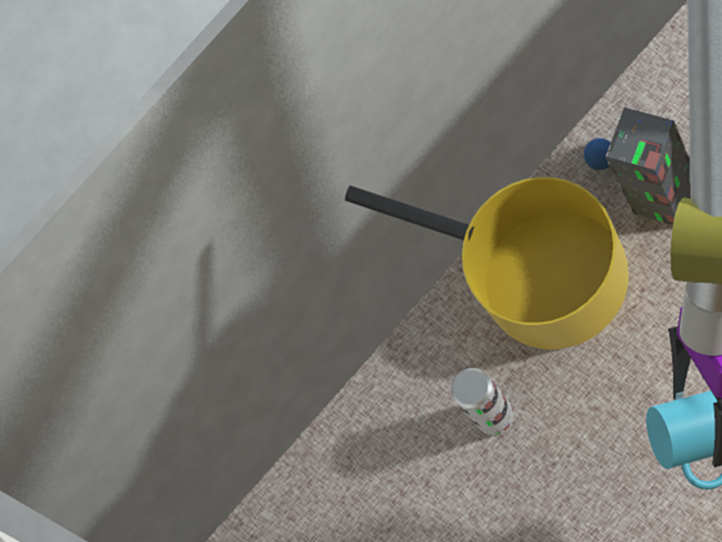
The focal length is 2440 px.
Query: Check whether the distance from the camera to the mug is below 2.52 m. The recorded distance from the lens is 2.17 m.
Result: Yes
